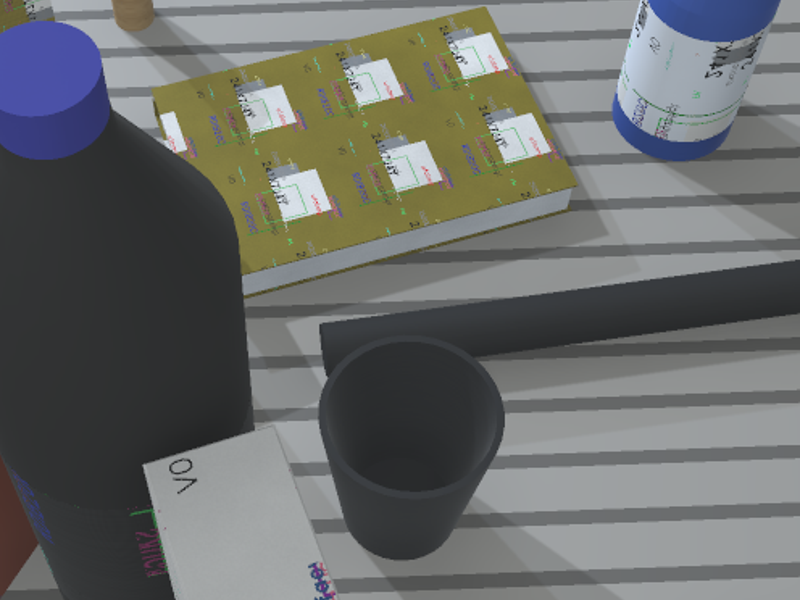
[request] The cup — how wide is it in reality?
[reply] 0.069 m
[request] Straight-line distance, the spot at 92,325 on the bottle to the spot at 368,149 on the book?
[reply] 0.345 m
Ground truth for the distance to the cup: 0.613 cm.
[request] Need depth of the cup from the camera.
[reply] Roughly 0.613 m. The 0.613 cm figure must have the wrong number or unit.
